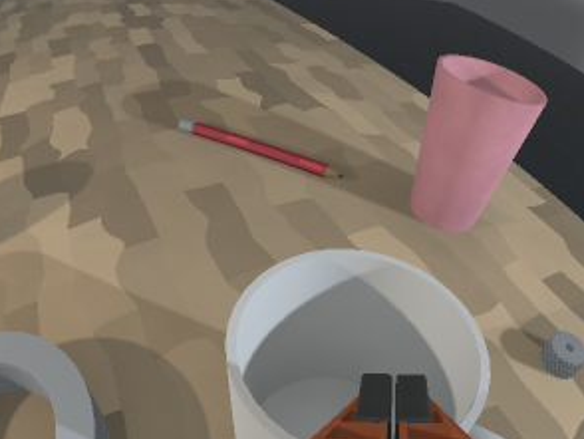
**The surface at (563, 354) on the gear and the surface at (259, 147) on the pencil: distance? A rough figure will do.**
0.25 m.

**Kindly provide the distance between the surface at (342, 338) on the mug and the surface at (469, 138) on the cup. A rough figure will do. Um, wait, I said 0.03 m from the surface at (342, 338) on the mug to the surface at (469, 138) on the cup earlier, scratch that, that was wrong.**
0.14 m.

